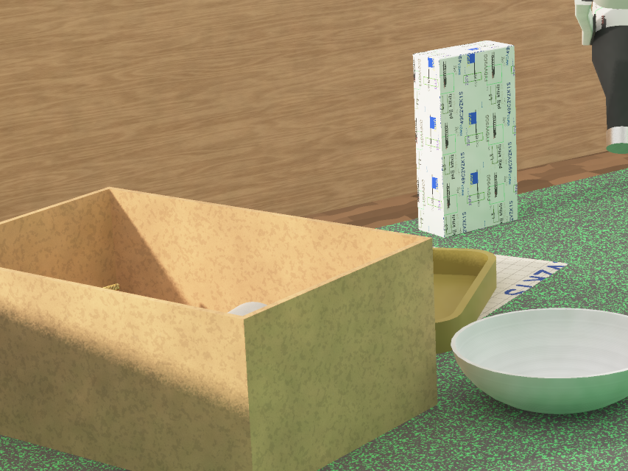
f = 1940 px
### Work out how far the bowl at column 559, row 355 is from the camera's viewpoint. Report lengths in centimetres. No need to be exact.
139 centimetres

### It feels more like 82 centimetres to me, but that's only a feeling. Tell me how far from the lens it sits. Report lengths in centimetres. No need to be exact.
139 centimetres

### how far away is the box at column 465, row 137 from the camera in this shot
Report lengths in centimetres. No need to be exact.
174 centimetres

